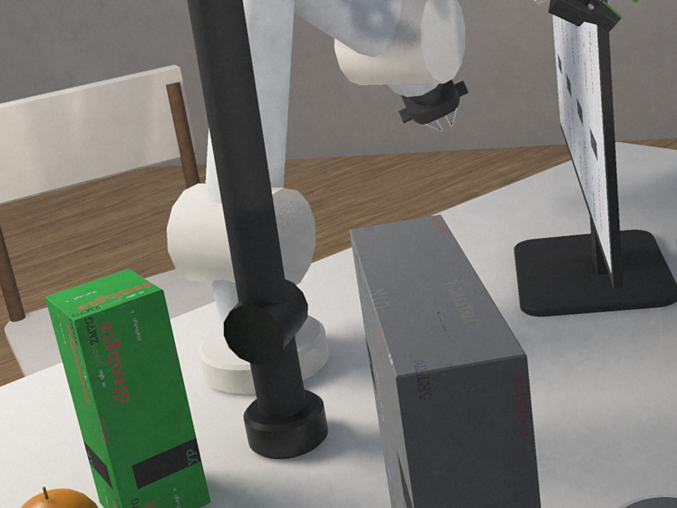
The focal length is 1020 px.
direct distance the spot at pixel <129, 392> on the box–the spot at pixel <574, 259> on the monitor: 62.5 cm
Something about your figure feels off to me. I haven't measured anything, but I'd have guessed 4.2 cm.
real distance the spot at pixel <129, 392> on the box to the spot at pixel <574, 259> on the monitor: 62.5 cm
